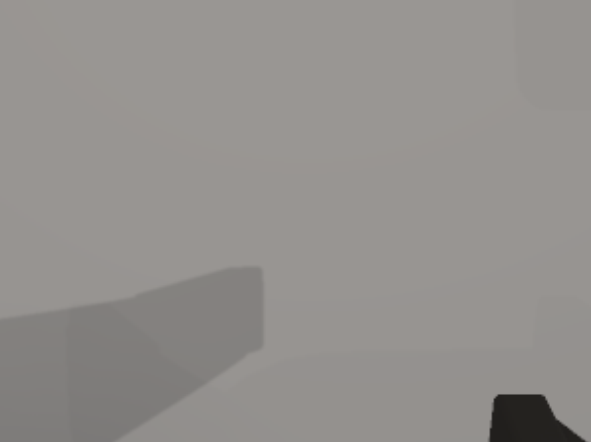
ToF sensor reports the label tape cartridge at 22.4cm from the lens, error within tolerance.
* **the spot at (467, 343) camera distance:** 21.7cm
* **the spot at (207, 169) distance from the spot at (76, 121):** 2.5cm
